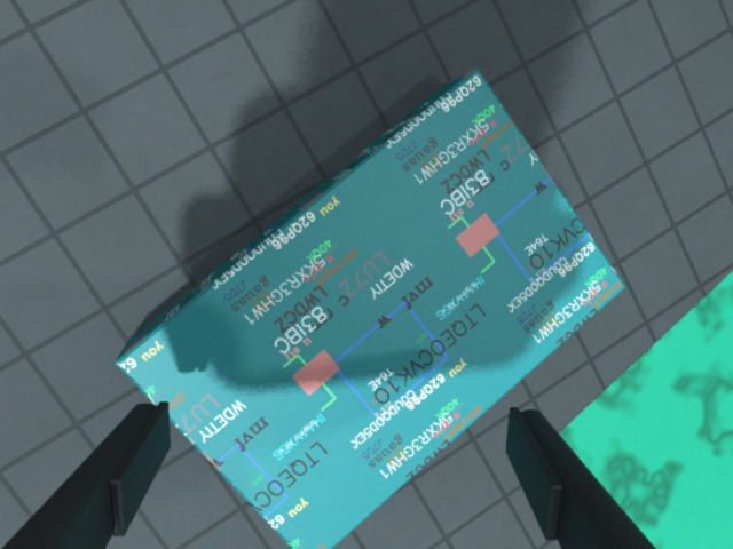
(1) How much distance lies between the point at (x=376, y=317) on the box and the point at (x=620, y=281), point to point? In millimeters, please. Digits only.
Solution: 73
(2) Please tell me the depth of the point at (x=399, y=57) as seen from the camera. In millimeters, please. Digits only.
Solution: 191
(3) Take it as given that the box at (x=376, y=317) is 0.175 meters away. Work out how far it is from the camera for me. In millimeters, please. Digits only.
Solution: 175
